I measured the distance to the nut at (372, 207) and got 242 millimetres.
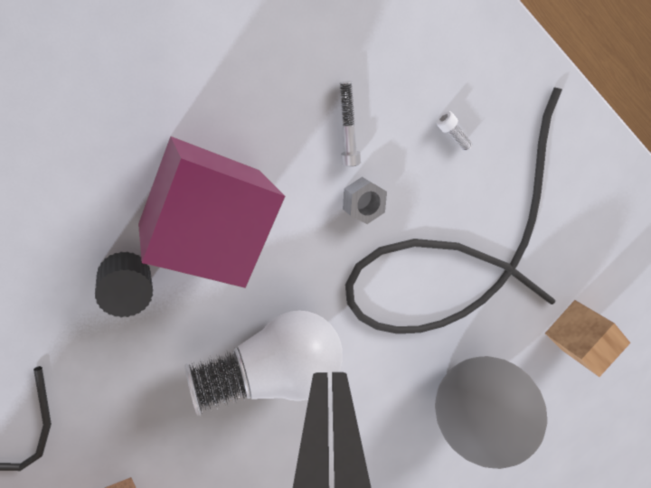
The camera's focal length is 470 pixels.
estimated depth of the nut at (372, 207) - 242 millimetres
